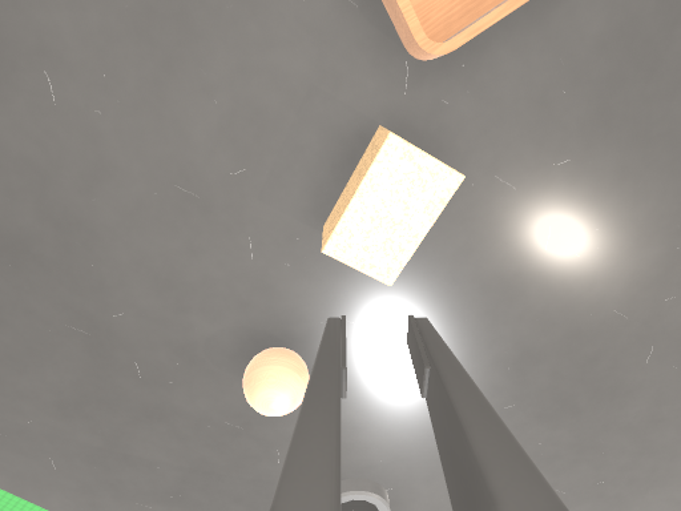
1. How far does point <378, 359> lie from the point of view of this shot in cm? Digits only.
40.6
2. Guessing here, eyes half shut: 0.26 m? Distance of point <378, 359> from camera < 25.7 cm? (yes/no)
no
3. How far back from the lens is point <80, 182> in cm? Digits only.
32.3
